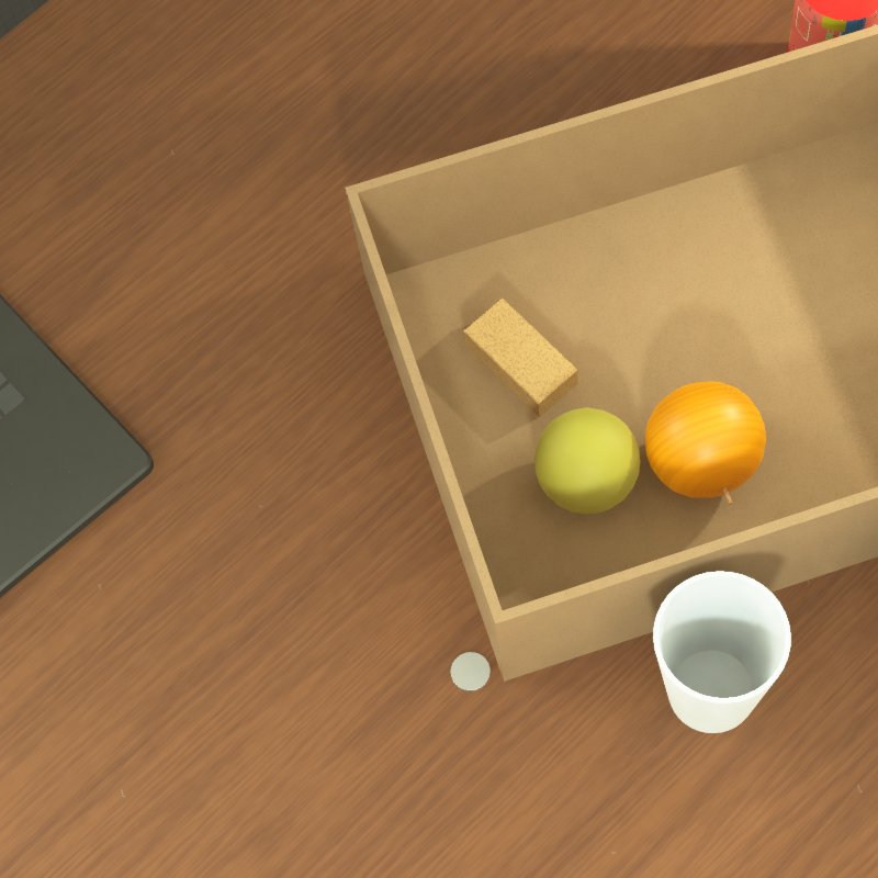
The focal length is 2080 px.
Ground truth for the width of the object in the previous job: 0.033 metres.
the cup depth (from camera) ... 1.29 metres
